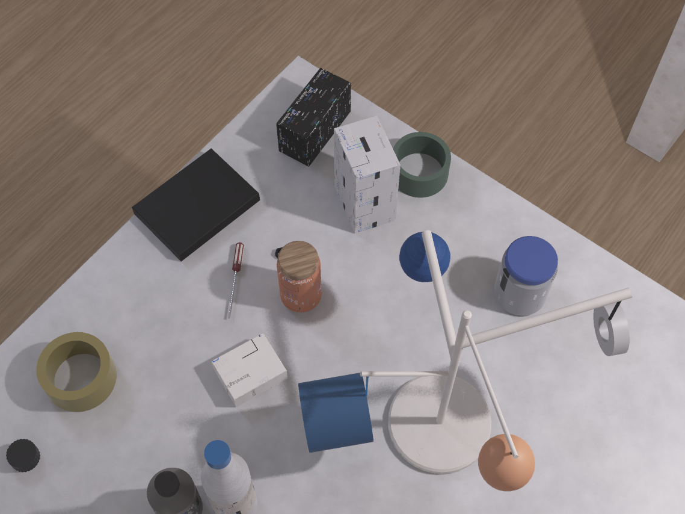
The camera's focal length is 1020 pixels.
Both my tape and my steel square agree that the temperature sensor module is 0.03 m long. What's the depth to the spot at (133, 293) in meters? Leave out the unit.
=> 1.53
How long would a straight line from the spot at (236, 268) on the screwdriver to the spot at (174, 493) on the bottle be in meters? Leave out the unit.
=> 0.39
